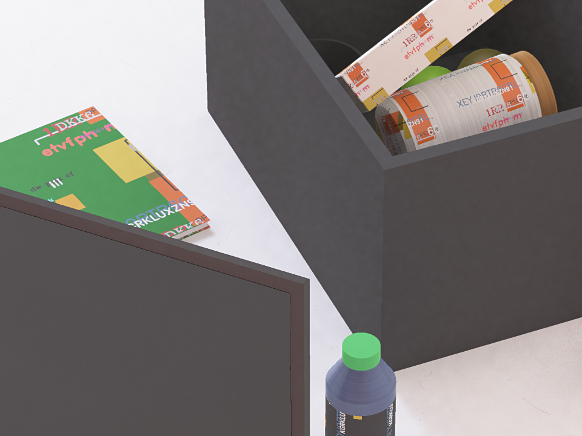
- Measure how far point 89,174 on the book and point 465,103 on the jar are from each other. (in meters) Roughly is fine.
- Approximately 0.4 metres
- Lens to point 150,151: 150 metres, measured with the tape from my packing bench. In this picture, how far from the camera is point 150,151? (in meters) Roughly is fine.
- I think there's been a mix-up: it looks like 2.5 metres, not 150 metres.
